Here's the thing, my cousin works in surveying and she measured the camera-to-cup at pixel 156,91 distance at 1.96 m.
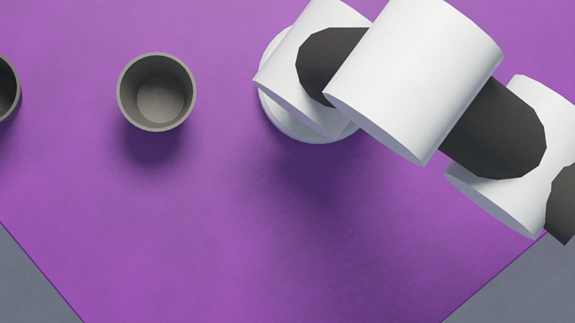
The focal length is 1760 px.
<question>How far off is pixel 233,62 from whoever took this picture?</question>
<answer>1.97 m</answer>
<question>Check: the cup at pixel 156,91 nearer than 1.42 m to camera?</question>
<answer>nope</answer>
